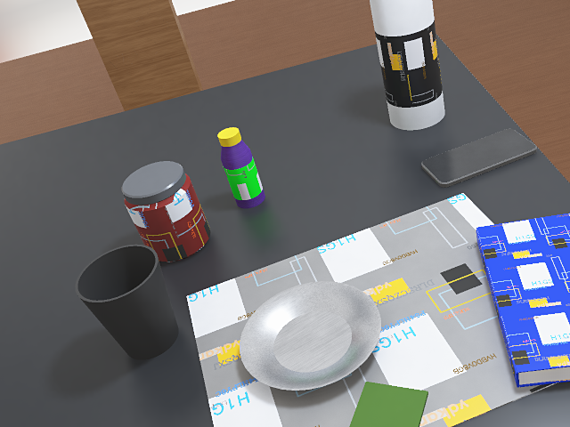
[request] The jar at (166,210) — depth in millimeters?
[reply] 823 mm
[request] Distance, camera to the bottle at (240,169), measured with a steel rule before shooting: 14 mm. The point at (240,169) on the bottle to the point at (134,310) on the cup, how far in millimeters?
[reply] 285 mm
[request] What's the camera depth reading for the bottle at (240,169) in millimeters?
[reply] 14 mm can't be right. It looks like about 898 mm.
